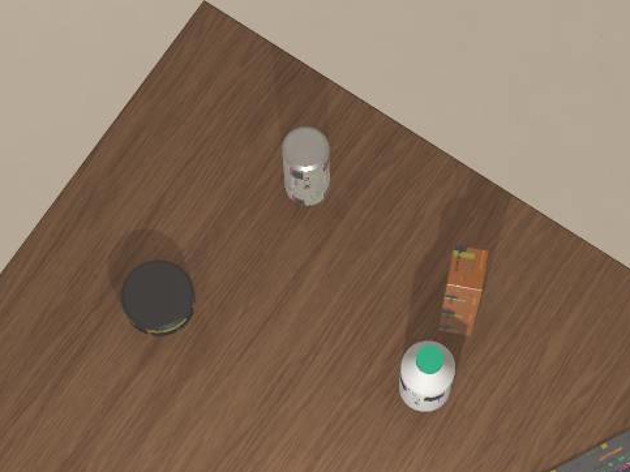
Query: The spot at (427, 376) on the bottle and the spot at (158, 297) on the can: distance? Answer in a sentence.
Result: From the spot at (427, 376) on the bottle to the spot at (158, 297) on the can it is 34 cm.
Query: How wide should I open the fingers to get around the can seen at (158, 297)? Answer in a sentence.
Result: Edge to edge, the can seen at (158, 297) spans 8 cm.
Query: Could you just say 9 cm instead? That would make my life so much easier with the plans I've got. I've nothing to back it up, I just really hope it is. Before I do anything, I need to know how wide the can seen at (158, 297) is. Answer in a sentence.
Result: Edge to edge, the can seen at (158, 297) spans 8 cm.
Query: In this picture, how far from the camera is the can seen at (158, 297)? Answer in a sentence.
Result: In camera coordinates, the can seen at (158, 297) has a depth of 237 cm.
